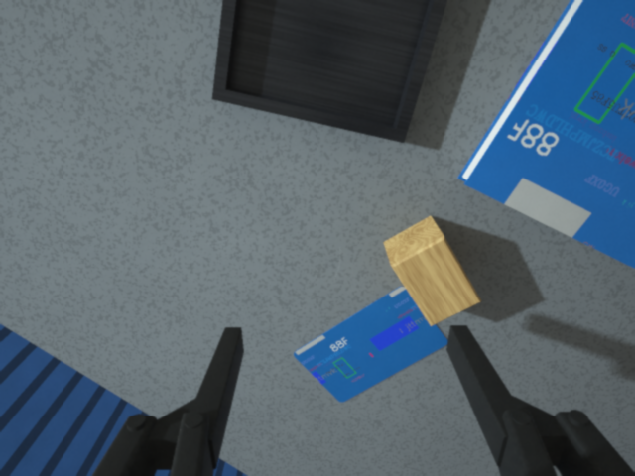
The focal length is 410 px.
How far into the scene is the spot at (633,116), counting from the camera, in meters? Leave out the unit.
0.192
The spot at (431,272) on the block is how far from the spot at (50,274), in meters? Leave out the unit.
0.22
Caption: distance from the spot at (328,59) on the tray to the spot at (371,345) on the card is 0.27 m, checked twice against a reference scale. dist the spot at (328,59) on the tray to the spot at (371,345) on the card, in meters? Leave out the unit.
0.27
